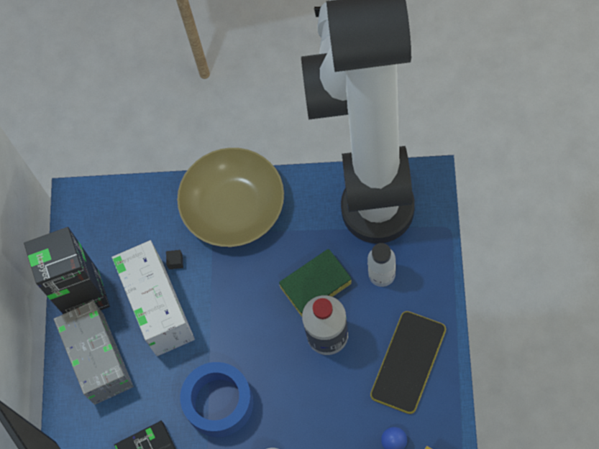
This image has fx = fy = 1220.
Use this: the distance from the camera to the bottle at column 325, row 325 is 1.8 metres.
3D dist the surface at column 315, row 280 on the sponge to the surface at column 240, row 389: 0.2 metres.
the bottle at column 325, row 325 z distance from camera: 1.8 metres.
